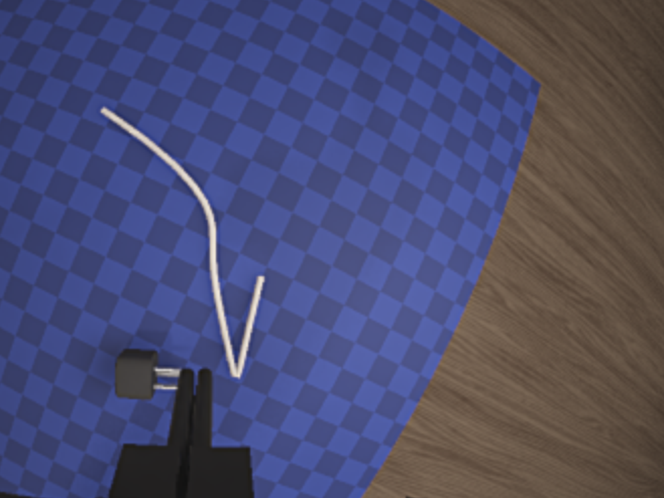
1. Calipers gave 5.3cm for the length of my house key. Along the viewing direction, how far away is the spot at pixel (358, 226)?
32.6cm
